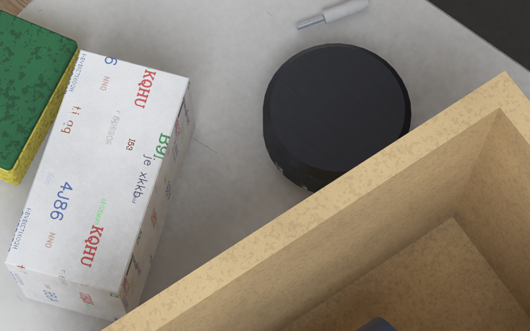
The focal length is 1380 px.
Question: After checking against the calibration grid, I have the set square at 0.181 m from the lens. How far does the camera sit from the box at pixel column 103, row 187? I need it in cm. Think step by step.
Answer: Actual size ~ 14.3 cm
Edges: (63, 307), (141, 65)
Size in the image = sqrt((141 - 63)**2 + (307 - 65)**2) = 254 px
Depth = focal length * actual size / size in the image = 1380 * 14.3 / 254 = 77.7 cm
